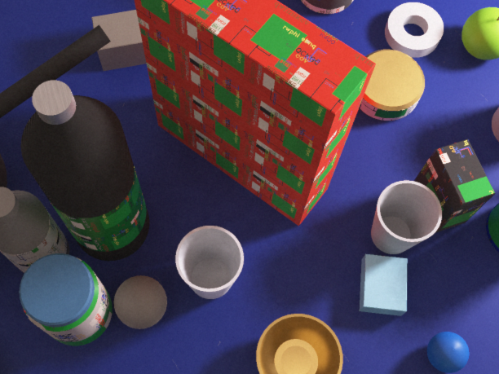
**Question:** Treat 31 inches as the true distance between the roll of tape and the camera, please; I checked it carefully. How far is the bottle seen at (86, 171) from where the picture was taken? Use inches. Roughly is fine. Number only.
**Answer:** 20

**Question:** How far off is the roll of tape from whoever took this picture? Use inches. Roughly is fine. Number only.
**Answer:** 31

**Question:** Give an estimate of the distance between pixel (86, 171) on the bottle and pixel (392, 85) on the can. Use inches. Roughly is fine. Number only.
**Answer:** 14

